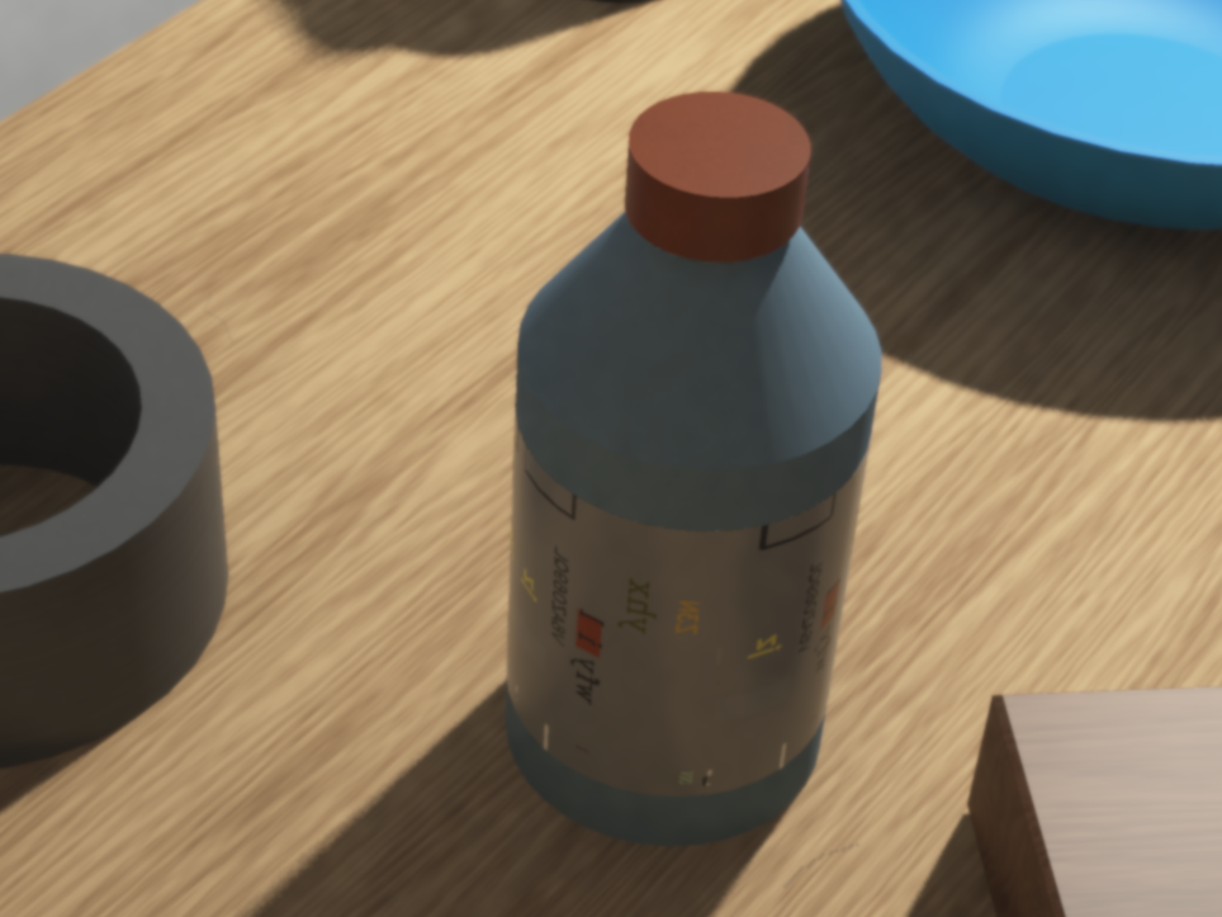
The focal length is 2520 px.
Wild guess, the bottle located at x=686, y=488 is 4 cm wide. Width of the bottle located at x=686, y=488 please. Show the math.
Distance from the camera: about 44.7 cm
Endpoints: (514, 441), (861, 495)
Apparent size = sqrt((861 - 514)^2 + (495 - 441)^2) = 351 px
Physical size = distance from the camera * apparent size / focal length = 44.7 * 351 / 2520 = 6.2 cm
